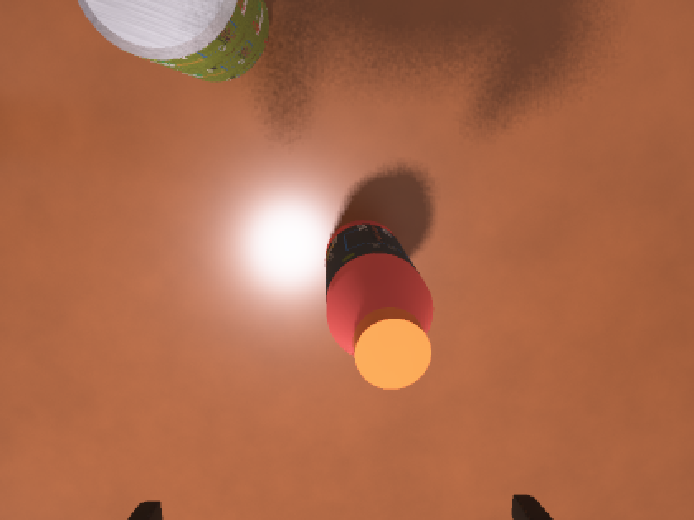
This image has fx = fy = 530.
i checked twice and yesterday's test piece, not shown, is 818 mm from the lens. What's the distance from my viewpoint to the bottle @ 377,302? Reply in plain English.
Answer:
About 224 mm.
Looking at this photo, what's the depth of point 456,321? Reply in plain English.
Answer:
About 373 mm.
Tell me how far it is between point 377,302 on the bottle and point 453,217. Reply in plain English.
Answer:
About 150 mm apart.
